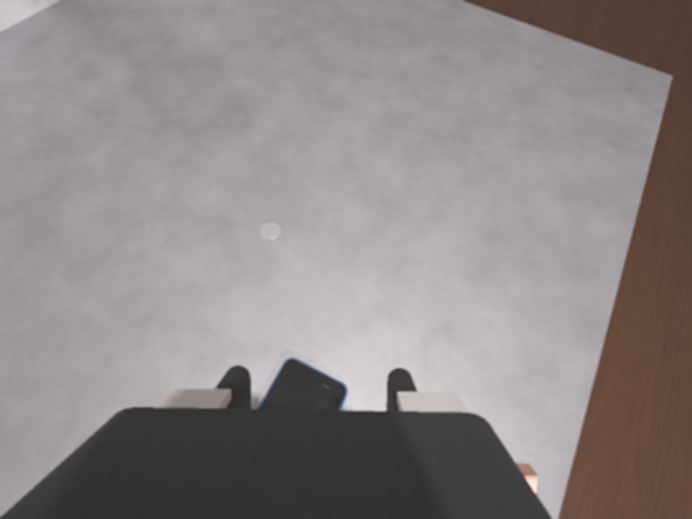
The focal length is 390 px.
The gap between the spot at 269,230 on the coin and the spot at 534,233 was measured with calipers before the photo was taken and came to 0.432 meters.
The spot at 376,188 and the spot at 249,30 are 0.516 meters apart.
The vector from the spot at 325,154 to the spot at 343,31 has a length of 0.383 meters.
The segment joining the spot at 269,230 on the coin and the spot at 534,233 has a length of 0.432 meters.
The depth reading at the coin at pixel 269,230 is 0.609 meters.
